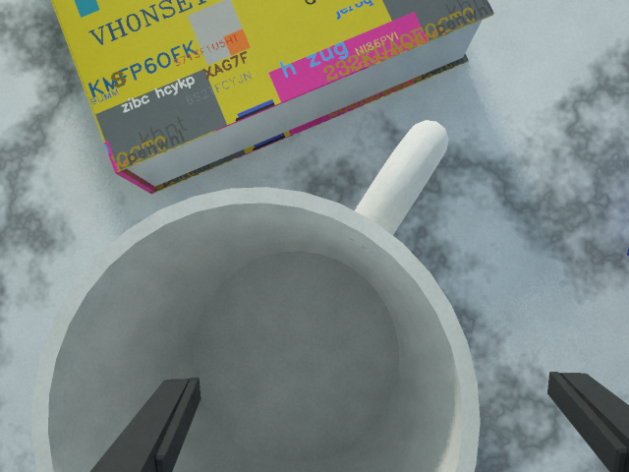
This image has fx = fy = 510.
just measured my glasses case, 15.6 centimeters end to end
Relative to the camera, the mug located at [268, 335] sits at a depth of 18.5 centimeters.
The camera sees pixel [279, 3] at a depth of 16.9 centimeters.
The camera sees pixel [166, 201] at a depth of 19.7 centimeters.
